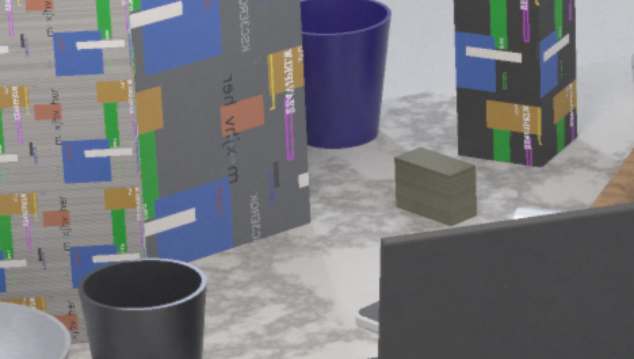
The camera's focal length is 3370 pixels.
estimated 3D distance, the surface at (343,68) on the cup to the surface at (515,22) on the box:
0.14 m
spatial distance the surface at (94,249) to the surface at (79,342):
0.07 m
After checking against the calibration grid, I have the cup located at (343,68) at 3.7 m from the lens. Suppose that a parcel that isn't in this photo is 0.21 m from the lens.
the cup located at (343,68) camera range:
3.7 m
